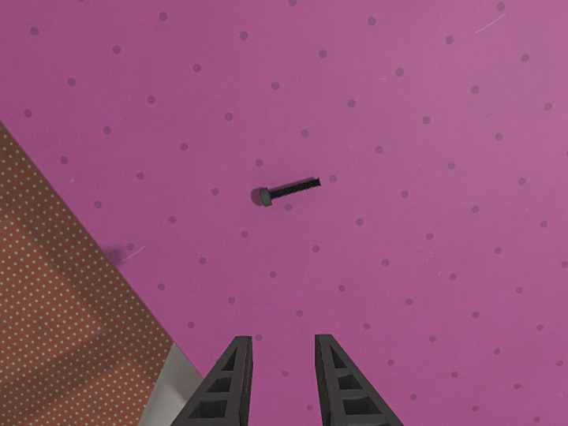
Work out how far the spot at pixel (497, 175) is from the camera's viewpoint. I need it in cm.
36.1 cm
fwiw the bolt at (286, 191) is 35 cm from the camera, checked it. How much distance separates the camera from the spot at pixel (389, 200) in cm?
36.4 cm
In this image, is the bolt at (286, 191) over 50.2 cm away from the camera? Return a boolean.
false
